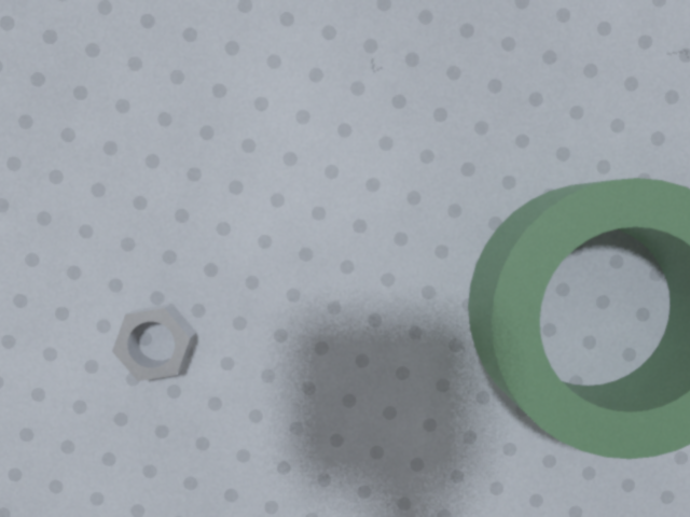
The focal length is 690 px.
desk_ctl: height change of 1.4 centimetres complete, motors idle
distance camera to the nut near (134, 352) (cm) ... 13
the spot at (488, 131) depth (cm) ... 14
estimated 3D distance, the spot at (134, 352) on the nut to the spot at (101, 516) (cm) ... 4
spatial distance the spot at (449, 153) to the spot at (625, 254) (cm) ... 4
